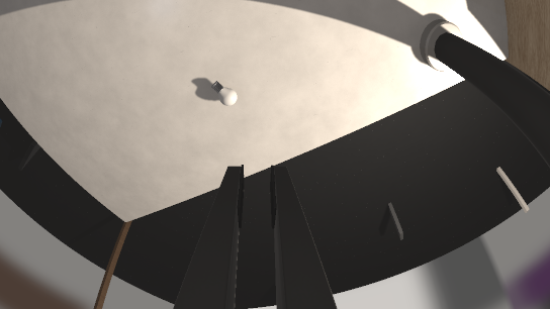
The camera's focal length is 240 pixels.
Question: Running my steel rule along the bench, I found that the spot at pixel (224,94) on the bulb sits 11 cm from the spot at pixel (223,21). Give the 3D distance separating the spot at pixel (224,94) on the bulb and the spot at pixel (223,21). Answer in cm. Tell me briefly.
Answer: It comes to 11 cm.

